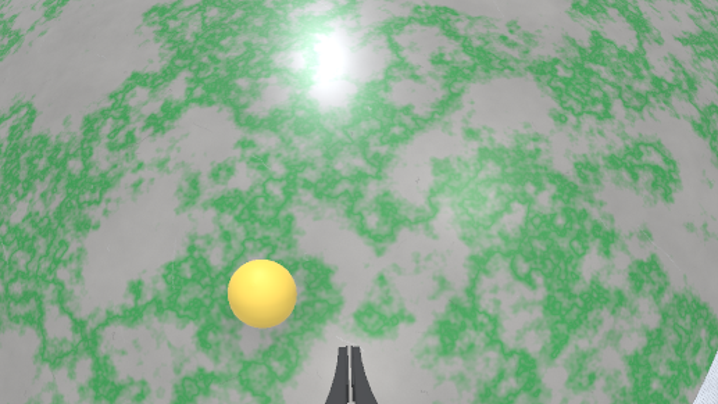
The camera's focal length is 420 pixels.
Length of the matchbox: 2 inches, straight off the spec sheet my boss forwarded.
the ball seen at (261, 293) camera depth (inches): 8
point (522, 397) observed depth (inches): 9
